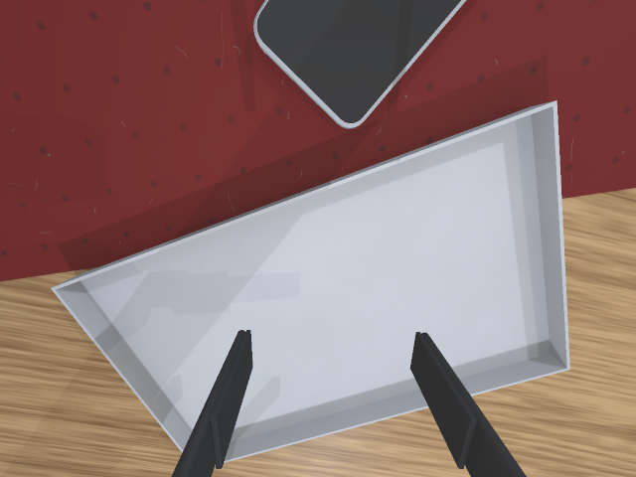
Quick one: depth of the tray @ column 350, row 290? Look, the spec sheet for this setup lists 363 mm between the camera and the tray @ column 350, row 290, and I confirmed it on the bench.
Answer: 363 mm
